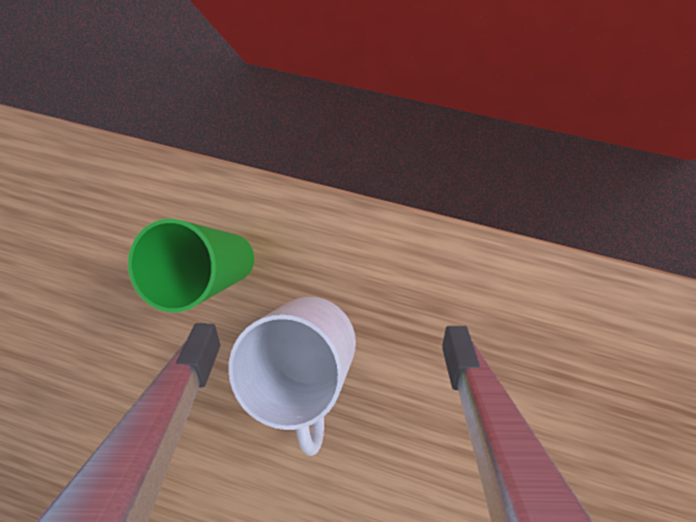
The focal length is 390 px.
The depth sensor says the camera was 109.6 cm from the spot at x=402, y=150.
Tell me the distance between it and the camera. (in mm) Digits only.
1096
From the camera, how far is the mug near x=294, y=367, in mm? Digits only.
360
